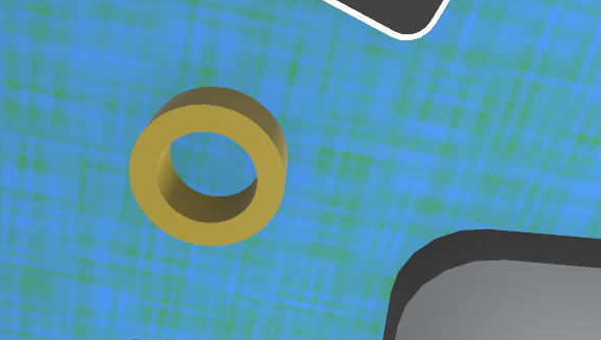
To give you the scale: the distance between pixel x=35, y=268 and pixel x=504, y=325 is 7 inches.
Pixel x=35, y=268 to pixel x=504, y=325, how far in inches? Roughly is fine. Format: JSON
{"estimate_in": 7}

